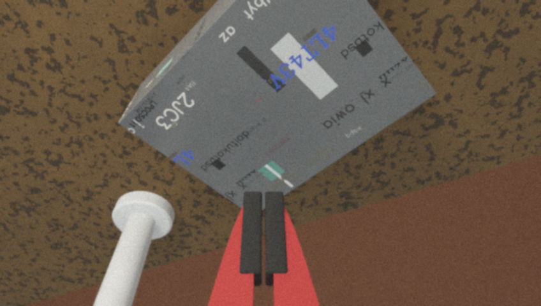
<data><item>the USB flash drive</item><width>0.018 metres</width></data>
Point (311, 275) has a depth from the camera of 1.973 metres.
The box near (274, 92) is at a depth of 0.348 metres.
